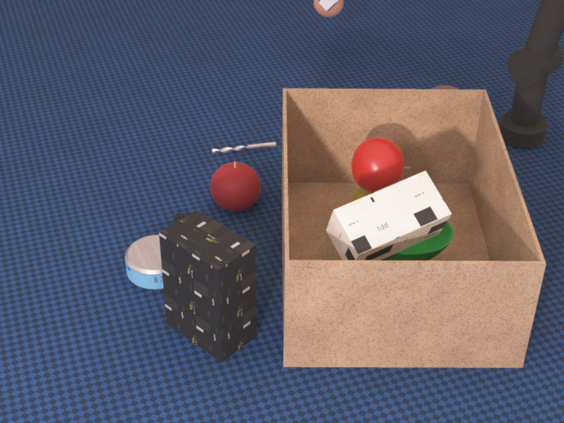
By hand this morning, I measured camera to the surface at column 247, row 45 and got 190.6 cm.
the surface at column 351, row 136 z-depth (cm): 147.8
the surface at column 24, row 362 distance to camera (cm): 121.6
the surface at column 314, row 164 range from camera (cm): 150.8
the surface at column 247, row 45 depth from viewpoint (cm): 190.6
